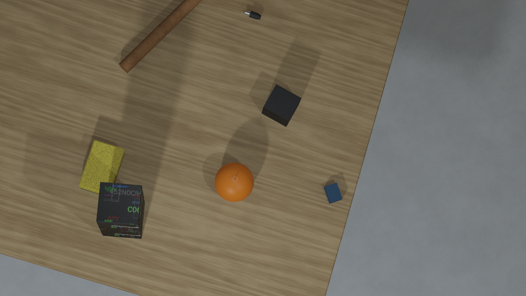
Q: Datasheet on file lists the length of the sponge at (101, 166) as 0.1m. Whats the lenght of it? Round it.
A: 0.1m.
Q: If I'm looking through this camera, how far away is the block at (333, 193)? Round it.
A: 2.6m.
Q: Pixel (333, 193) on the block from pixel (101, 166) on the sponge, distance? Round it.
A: 0.5m.
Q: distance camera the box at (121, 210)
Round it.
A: 2.4m.
